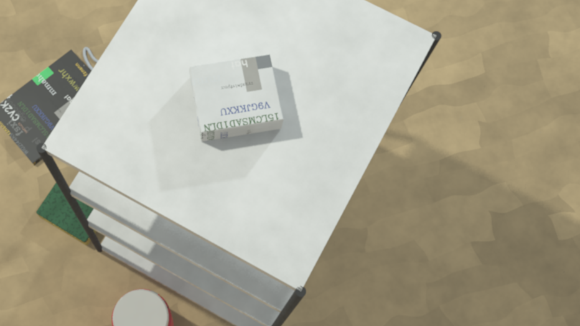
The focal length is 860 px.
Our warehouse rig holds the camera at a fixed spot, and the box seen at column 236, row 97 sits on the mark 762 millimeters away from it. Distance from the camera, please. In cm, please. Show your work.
Distance from the camera = 76.2 cm (given)
There's nothing to calculate: the depth is 76.2 cm.
